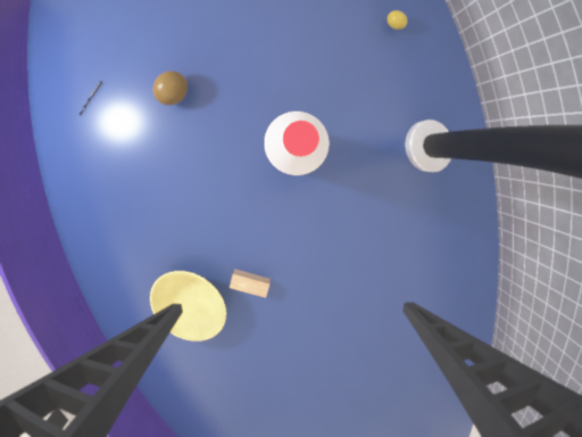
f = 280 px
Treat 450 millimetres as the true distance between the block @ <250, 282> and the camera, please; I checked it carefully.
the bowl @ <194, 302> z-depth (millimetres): 476
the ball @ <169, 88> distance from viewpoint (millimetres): 350
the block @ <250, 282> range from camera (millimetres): 450
